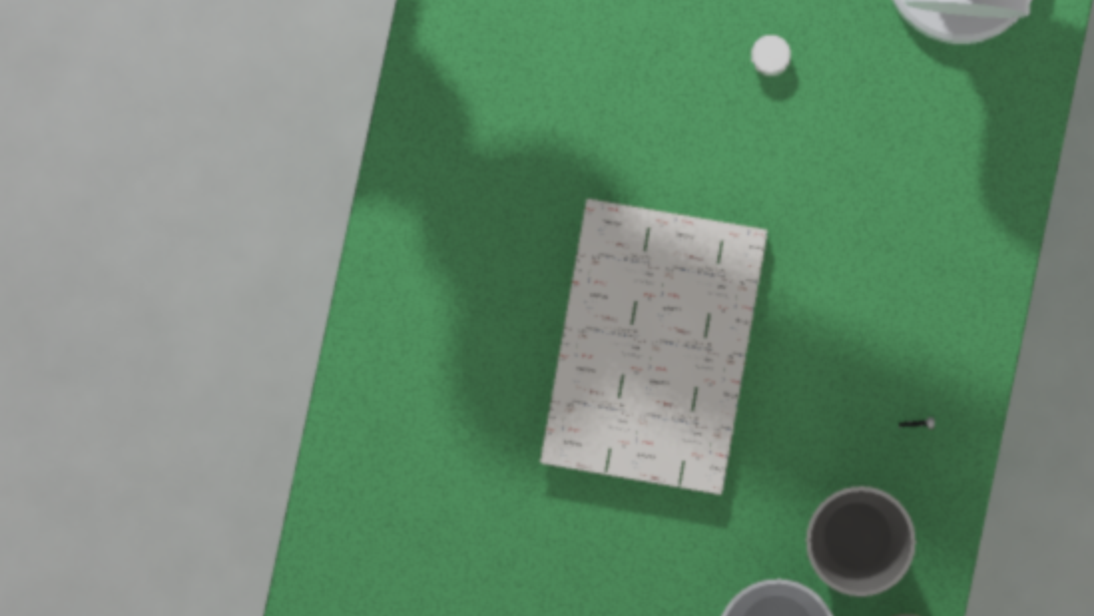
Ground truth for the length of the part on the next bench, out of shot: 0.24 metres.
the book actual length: 0.2 metres
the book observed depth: 3.1 metres
